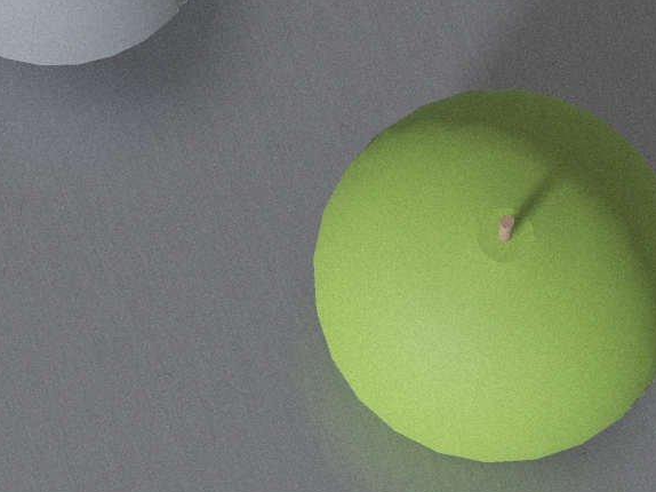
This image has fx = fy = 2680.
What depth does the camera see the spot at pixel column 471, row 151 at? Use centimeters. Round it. 48 centimeters
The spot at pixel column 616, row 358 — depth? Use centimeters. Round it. 48 centimeters
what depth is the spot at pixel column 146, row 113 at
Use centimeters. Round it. 55 centimeters
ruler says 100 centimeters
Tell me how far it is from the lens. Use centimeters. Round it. 100 centimeters
